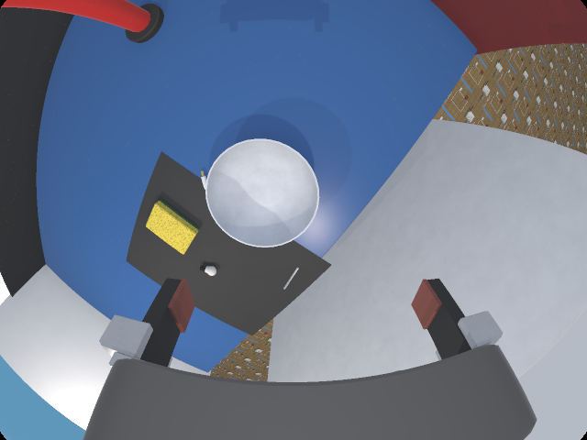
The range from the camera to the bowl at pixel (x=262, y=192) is 42.5 centimetres.
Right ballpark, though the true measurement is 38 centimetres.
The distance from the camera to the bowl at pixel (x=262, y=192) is 38 centimetres.
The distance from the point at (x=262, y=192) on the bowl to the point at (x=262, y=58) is 22.6 centimetres.
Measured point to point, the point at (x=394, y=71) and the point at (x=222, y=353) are 85.4 centimetres apart.
